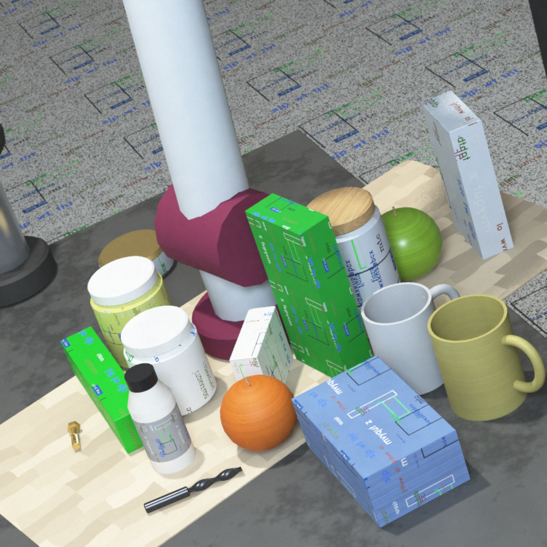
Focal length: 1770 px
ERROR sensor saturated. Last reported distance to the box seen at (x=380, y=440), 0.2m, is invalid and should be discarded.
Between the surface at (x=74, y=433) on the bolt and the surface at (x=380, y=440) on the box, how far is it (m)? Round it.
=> 0.4m
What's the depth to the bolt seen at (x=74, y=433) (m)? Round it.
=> 1.8m
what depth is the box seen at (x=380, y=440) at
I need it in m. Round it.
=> 1.6m
